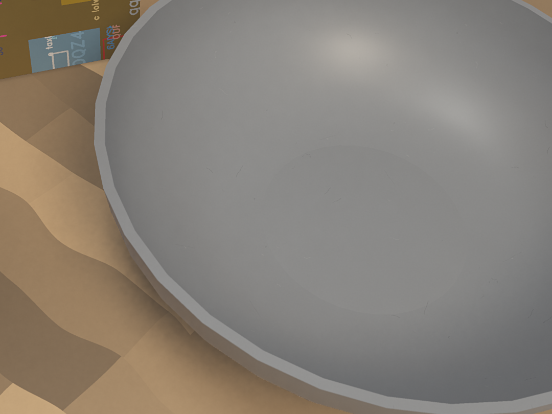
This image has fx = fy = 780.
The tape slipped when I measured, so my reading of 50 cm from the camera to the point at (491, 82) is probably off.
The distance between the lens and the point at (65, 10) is 29.2 cm.
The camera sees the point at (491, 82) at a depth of 30.9 cm.
